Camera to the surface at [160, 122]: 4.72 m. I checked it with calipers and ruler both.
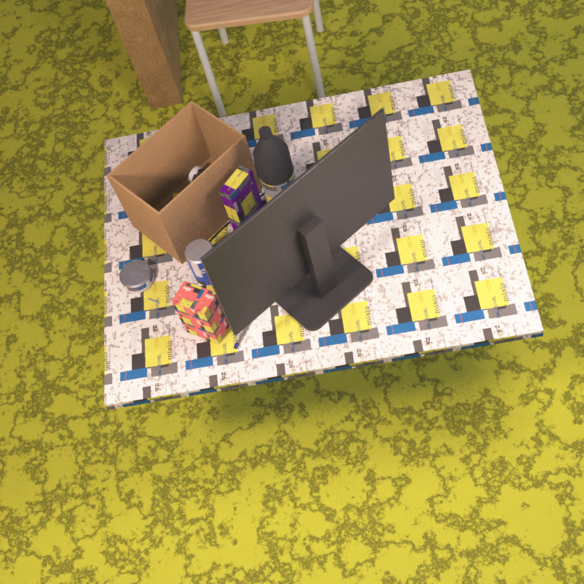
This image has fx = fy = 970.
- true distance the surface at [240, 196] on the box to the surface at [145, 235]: 0.42 m
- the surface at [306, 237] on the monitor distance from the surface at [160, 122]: 2.17 m
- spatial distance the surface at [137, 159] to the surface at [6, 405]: 1.43 m
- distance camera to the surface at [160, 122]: 4.72 m
